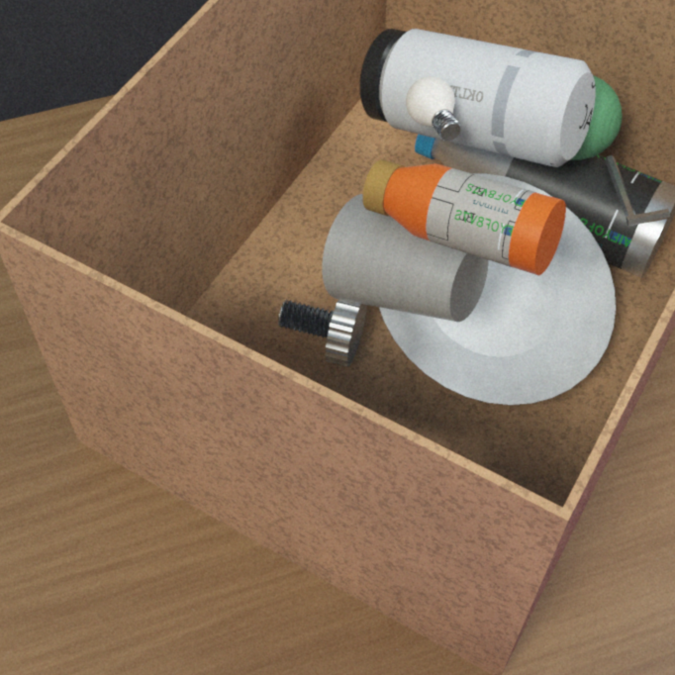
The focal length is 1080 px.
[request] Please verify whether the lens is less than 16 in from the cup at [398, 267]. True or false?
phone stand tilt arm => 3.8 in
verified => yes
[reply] false
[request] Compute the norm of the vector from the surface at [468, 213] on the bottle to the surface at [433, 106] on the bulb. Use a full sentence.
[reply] As the crow flies, the surface at [468, 213] on the bottle to the surface at [433, 106] on the bulb is 4 in.
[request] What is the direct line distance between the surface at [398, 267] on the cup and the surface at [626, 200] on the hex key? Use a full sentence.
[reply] In the real scene, the surface at [398, 267] on the cup and the surface at [626, 200] on the hex key are separated by 7.2 in, point to point.
